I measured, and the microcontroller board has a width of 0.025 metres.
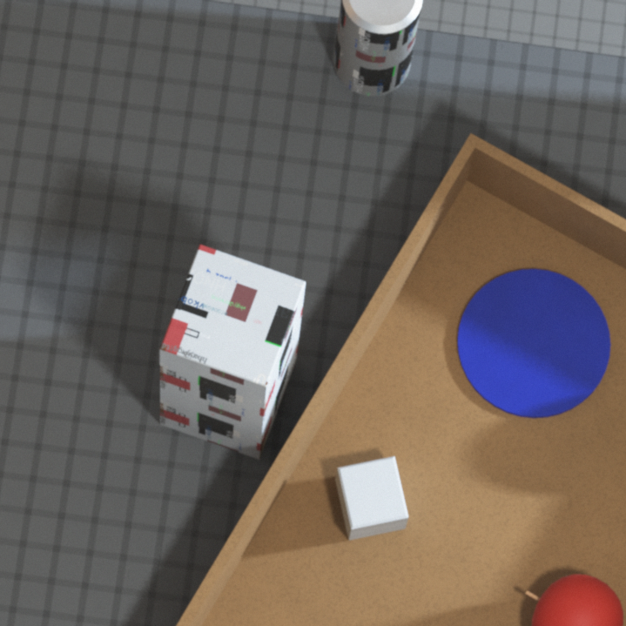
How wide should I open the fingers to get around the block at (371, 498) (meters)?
roughly 0.04 metres
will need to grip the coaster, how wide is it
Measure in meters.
roughly 0.1 metres
